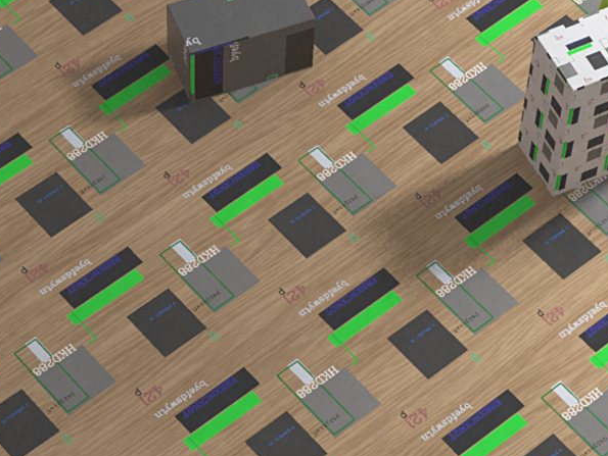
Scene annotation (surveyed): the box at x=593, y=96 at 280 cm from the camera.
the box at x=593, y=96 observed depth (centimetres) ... 280
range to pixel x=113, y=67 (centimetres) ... 301
